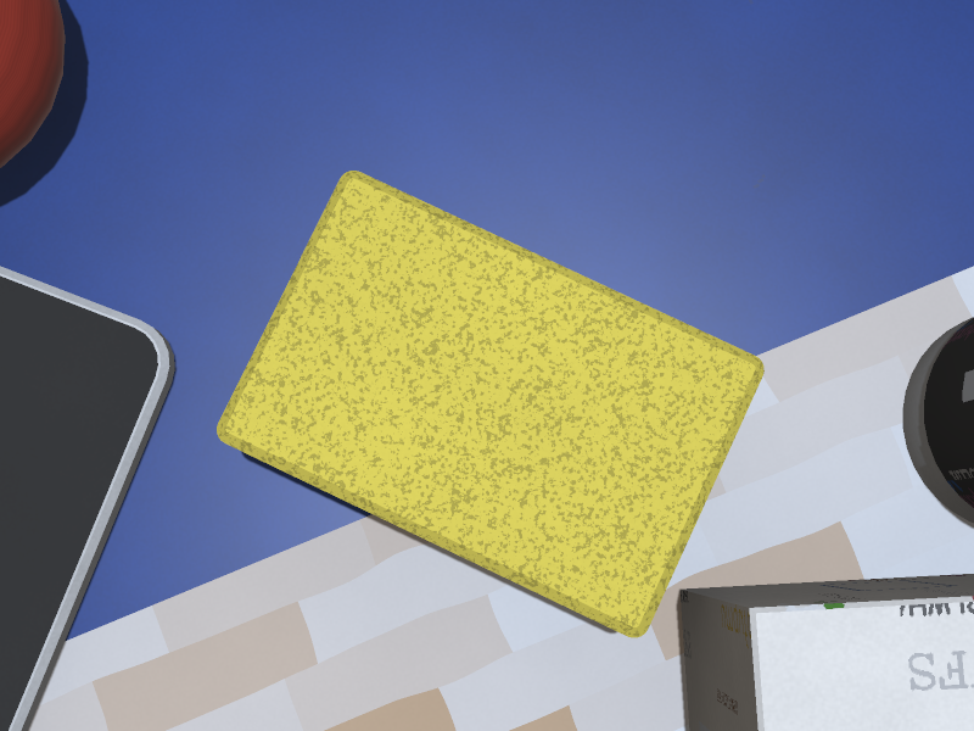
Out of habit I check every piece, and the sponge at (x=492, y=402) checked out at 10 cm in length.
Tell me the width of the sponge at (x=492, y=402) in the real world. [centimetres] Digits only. 6.5
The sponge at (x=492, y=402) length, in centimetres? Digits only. 10
